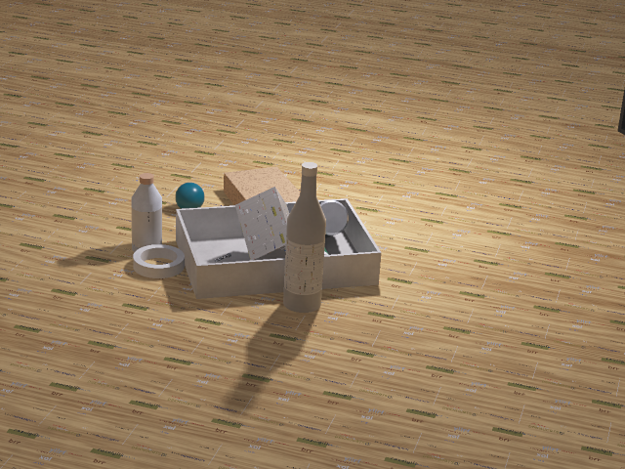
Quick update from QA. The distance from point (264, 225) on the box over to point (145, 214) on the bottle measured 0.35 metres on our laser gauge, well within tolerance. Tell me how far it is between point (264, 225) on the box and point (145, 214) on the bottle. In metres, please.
I get 0.35 metres.
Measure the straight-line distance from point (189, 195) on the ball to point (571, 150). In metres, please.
It comes to 1.48 metres.
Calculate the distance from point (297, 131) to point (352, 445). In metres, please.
I get 1.92 metres.
